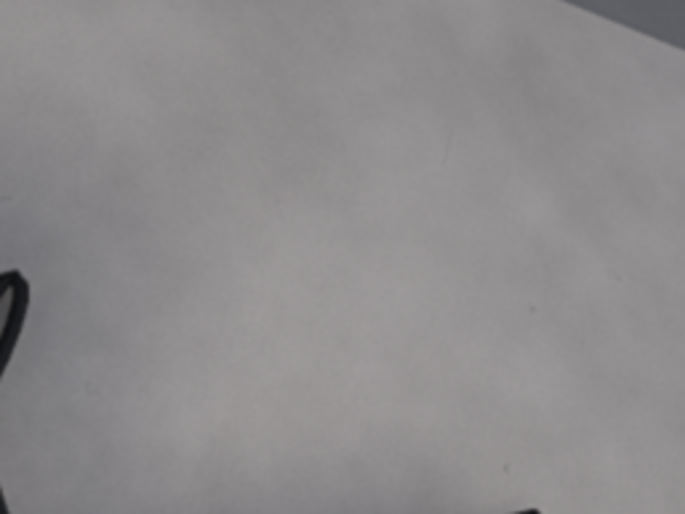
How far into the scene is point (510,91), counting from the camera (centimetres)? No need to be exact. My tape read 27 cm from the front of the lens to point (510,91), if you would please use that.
27 cm
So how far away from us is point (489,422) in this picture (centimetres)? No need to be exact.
21 cm
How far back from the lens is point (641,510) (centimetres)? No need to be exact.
22 cm
